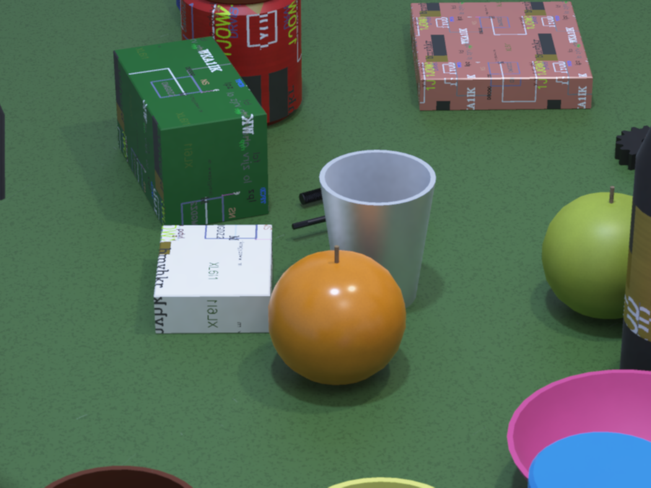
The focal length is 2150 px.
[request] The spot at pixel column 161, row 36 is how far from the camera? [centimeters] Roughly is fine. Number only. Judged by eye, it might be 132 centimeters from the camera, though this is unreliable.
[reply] 161
